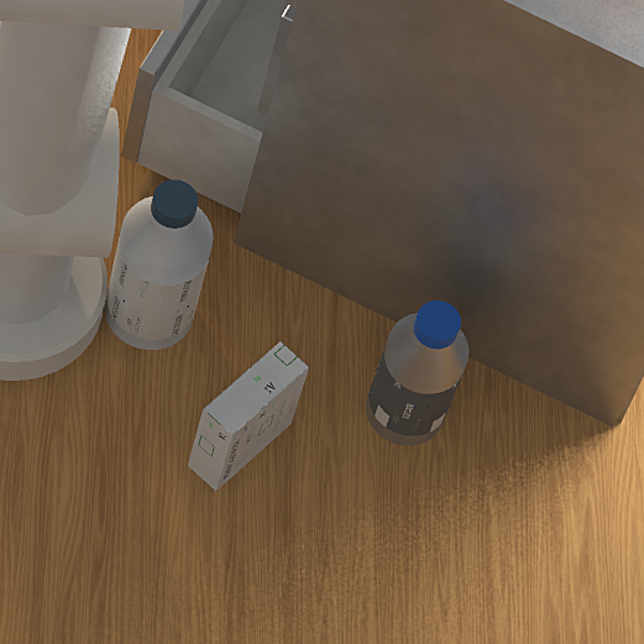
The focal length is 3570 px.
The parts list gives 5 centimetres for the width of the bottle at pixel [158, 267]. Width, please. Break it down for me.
Real size = 5.0 cm (as stated)
Answer: 5.0 cm
